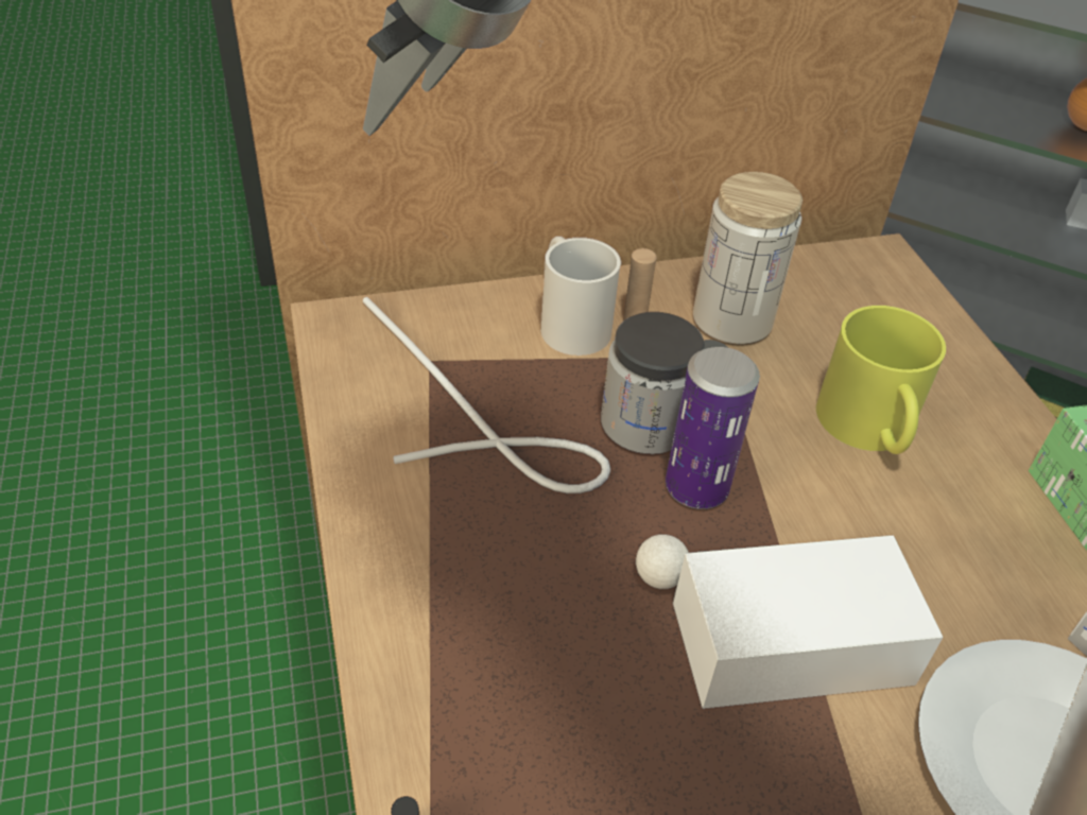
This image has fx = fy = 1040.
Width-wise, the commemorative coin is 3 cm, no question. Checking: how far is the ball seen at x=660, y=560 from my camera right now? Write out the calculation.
Physical size ≈ 3.2 cm
Edges: (638, 554), (681, 567)
Apparent size = √((681 - 638)² + (567 - 554)²) = 45 px
Distance from the camera = focal length · physical size / apparent size = 1040 · 3.2 / 45 = 74.0 cm
